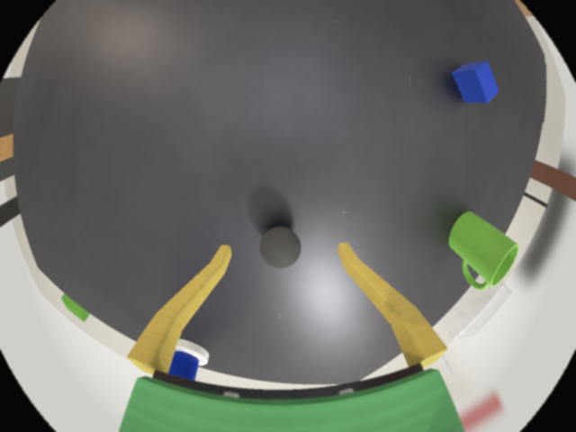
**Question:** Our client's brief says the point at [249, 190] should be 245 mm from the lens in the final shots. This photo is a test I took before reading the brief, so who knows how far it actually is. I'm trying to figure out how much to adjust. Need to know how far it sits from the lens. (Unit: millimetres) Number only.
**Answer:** 182

